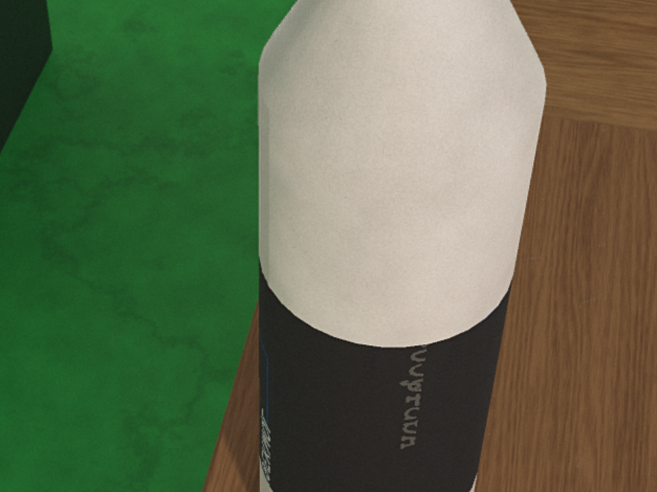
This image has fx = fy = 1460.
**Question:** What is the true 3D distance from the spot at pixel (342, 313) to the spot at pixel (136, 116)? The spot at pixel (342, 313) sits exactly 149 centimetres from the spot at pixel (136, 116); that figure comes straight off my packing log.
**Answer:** It's 149 centimetres.

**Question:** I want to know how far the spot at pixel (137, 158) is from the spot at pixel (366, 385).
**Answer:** It comes to 141.3 centimetres.

